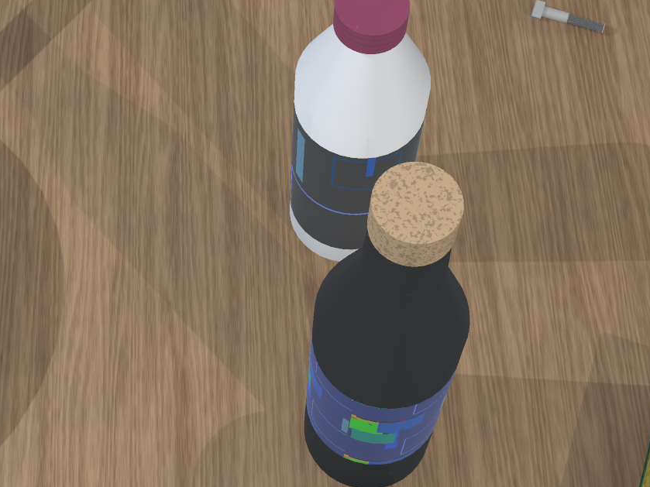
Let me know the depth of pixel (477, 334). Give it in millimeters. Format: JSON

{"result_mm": 659}

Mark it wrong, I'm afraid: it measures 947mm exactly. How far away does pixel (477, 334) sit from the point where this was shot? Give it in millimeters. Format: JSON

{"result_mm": 947}

